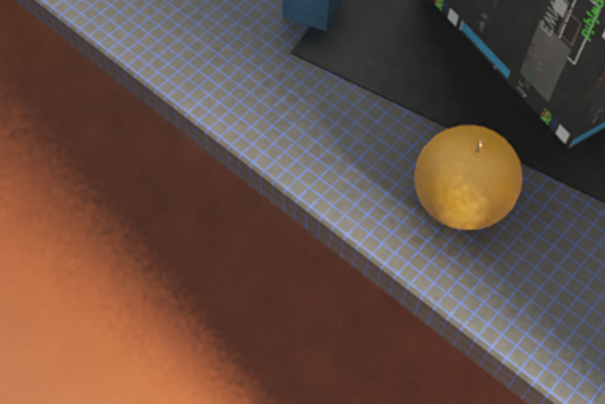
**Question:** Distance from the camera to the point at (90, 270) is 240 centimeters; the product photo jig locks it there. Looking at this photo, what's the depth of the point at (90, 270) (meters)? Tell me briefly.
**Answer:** The point at (90, 270) has a depth from the camera of 2.4 m.

